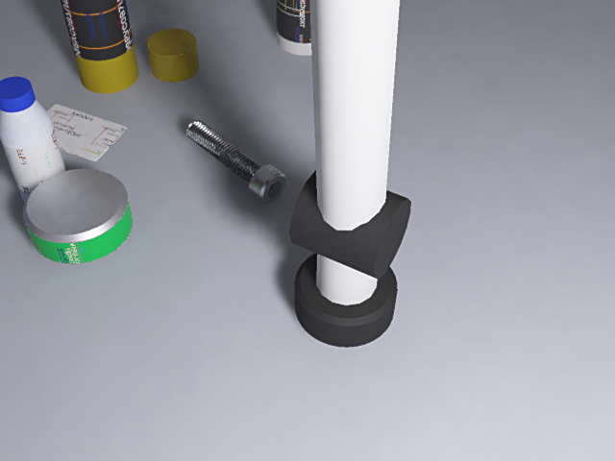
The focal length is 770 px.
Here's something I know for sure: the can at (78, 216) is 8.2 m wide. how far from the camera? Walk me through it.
8.2 m can't be right, so I'll go by the picture.
Actual span ≈ 8.2 cm
Edge pixels: (27, 229), (129, 203)
Span in pixels = √((129 - 27)² + (229 - 203)²) = 105 px
Depth = focal length × actual span / span in pixels = 770 × 8.2 / 105 = 60.1 cm
